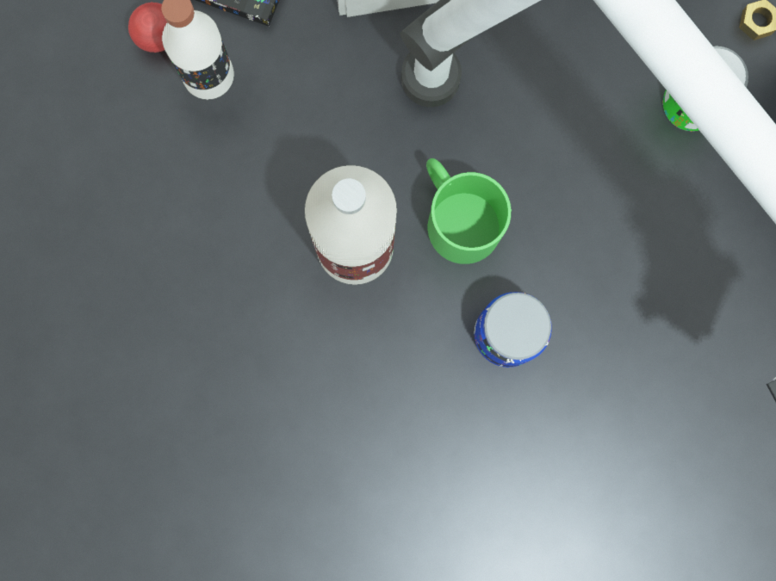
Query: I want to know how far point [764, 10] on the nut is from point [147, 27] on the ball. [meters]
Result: 0.71
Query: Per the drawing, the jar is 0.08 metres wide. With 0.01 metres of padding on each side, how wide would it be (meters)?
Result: 0.1
